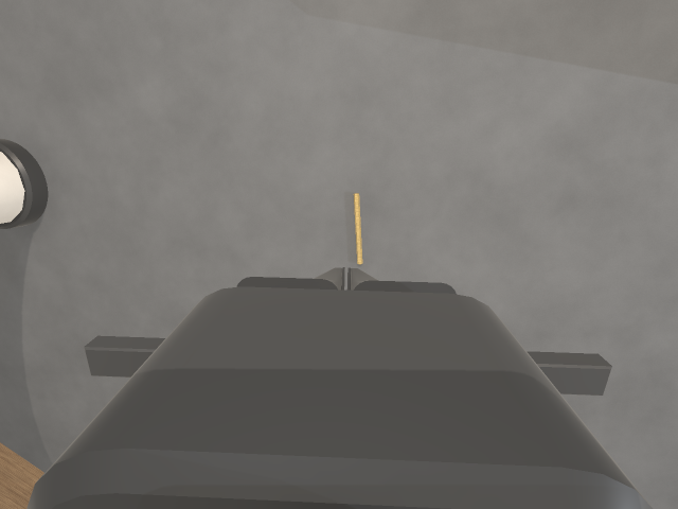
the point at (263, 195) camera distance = 0.337m
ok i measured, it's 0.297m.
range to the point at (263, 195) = 0.297m
